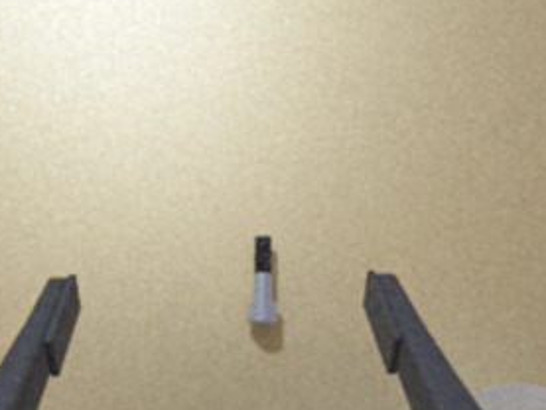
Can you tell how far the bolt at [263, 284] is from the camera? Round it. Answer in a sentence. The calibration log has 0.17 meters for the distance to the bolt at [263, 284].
In camera coordinates, the bolt at [263, 284] has a depth of 0.17 meters.
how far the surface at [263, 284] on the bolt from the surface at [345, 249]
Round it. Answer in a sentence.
Measured point to point, the surface at [263, 284] on the bolt and the surface at [345, 249] are 0.03 meters apart.
